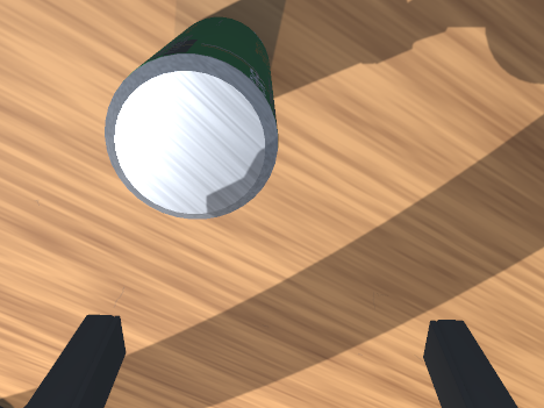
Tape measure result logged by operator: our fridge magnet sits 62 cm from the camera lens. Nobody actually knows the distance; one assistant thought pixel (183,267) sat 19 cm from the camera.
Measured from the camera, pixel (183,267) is 32.2 cm away.
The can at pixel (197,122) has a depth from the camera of 14.3 cm.
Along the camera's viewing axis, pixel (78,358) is 10.3 cm out.
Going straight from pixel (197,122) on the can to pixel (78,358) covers 7.2 cm.
